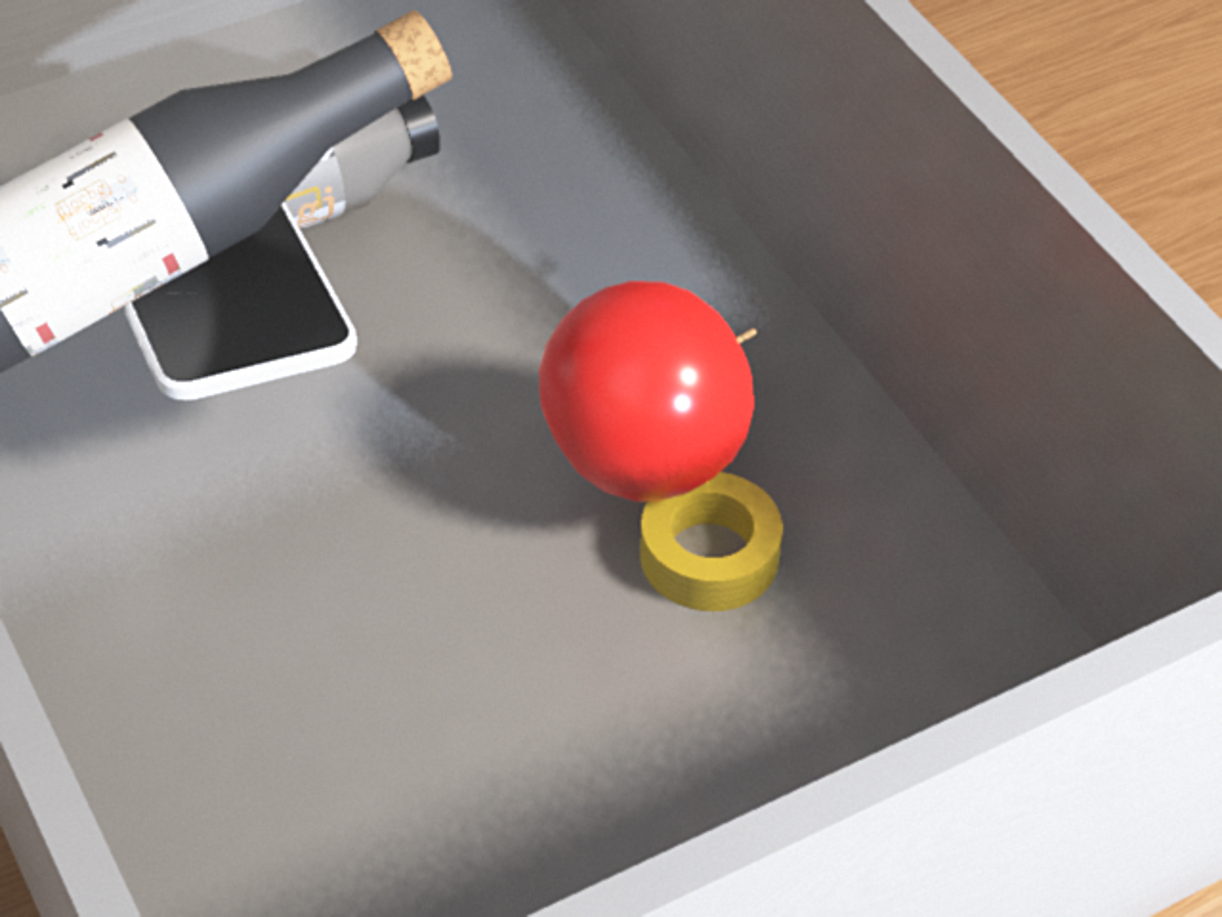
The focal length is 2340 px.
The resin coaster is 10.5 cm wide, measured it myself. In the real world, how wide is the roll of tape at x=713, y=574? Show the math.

Distance from the camera: about 88.1 cm
Edges: (642, 541), (779, 541)
Size in pixels = 779 - 642 = 137 px
Actual size = distance from the camera * size in pixels / focal length = 88.1 * 137 / 2340 = 5.2 cm
